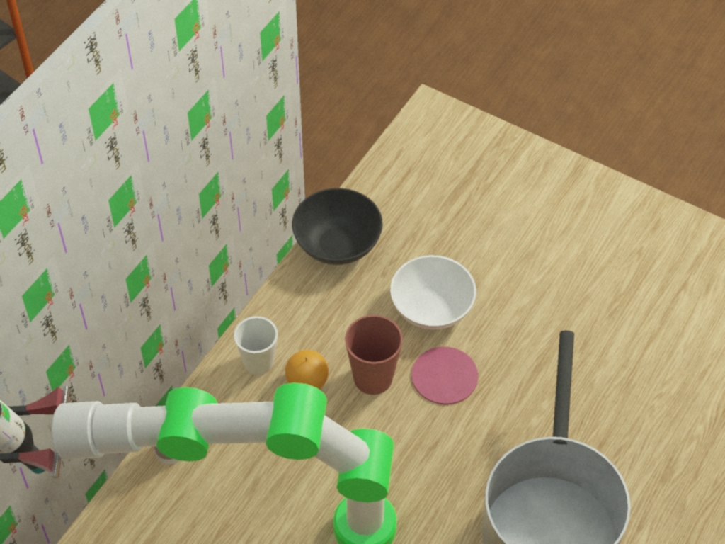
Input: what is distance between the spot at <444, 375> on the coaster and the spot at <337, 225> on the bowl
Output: ~0.34 meters
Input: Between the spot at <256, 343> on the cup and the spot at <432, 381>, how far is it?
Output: ~0.28 meters
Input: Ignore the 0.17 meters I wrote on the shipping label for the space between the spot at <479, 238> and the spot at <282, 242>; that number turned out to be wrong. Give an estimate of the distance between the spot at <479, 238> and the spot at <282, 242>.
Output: ~0.8 meters
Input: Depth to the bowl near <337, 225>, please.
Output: ~2.49 meters
